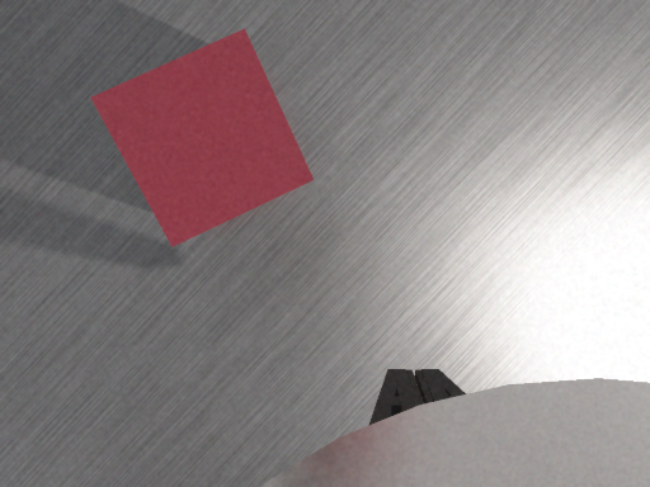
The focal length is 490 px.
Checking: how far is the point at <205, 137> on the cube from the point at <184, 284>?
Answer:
5.3cm.
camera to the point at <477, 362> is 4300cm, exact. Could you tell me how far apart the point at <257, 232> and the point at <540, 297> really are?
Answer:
9.3cm.
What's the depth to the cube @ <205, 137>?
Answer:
10cm.
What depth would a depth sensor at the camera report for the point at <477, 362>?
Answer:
I think there's been a mix-up: it looks like 15.7cm, not 4300cm.
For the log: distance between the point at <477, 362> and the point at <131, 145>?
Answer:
12.1cm.
